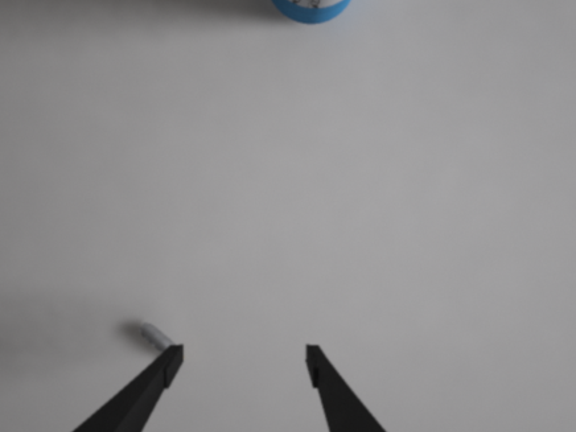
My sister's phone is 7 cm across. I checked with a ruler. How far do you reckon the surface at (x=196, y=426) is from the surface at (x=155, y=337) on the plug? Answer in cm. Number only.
8.2
